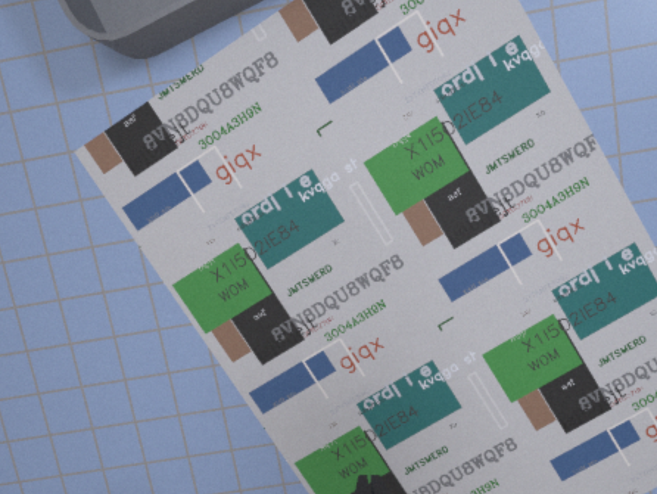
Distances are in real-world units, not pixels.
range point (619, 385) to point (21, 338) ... 30 cm
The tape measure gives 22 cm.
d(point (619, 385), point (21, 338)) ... 22 cm
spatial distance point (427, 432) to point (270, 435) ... 6 cm
